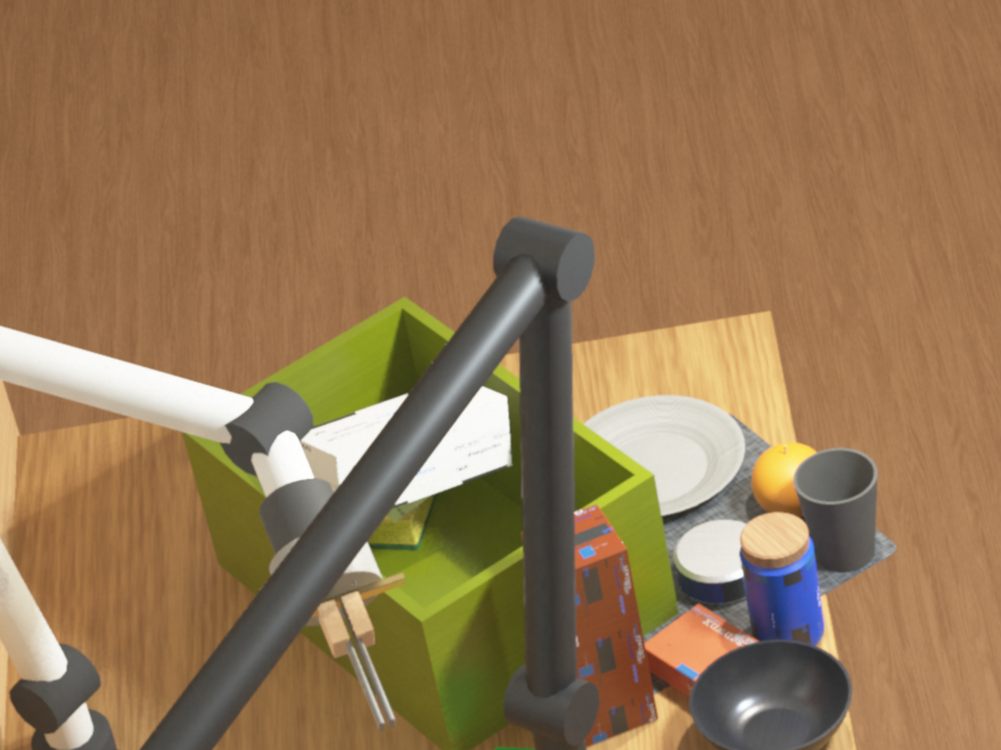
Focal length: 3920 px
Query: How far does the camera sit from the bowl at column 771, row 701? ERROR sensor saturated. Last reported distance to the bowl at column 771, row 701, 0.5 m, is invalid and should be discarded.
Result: Roughly 3.5 m.
